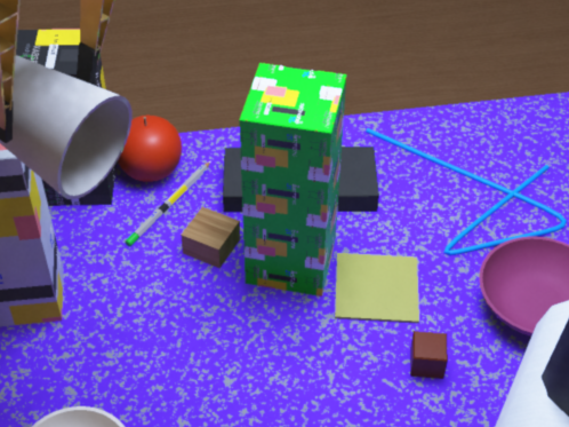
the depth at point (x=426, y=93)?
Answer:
Seen from the camera, point (x=426, y=93) lies at a depth of 2.16 metres.
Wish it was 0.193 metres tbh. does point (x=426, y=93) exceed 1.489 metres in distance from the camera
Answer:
Yes.
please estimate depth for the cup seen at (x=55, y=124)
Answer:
Seen from the camera, the cup seen at (x=55, y=124) lies at a depth of 0.63 metres.
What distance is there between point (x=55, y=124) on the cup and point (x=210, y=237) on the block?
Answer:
Measured point to point, point (x=55, y=124) on the cup and point (x=210, y=237) on the block are 0.318 metres apart.
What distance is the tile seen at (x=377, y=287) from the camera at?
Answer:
Relative to the camera, the tile seen at (x=377, y=287) sits at a depth of 0.92 metres.
